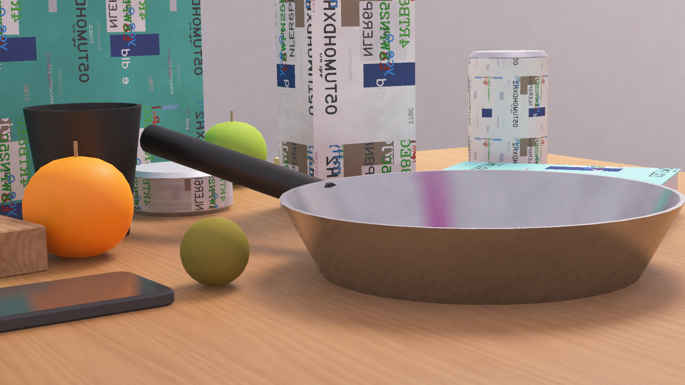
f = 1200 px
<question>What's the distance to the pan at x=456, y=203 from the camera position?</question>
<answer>82.8 cm</answer>
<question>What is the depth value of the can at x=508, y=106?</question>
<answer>97.6 cm</answer>
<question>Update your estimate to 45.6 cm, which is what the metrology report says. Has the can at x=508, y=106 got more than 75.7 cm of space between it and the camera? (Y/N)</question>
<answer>N</answer>
